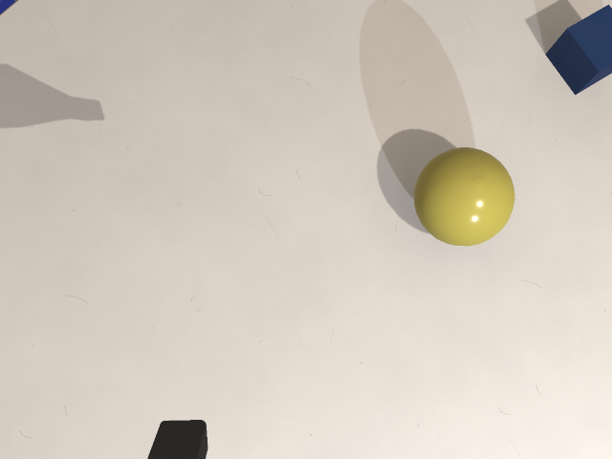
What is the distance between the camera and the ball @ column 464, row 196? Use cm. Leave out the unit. 38
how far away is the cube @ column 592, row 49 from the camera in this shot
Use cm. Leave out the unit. 43.1
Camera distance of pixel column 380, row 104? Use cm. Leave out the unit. 44.9
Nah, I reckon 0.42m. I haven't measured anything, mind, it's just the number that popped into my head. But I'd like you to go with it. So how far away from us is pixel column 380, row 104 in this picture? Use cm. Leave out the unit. 44.9
